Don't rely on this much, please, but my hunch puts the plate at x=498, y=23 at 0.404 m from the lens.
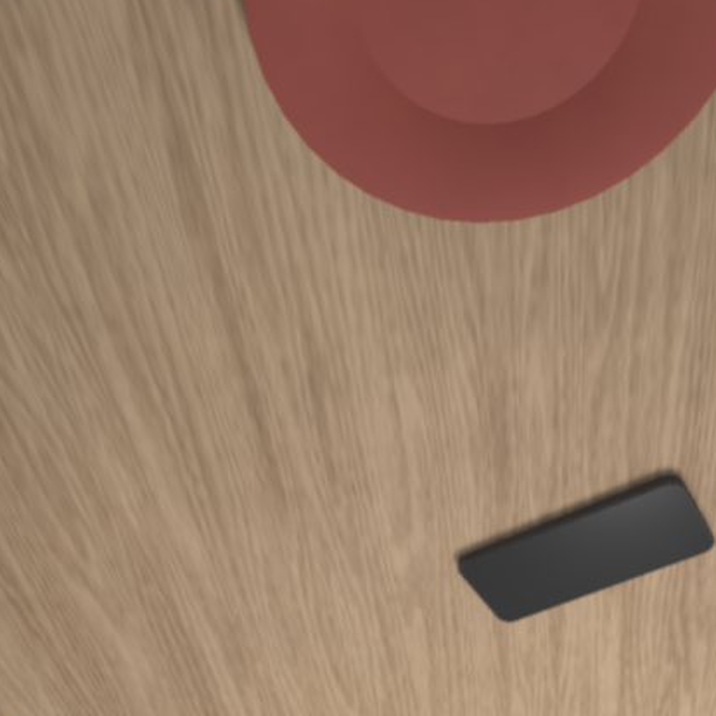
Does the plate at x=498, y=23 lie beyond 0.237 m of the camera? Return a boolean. True
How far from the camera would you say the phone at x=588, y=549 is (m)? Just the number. 0.545
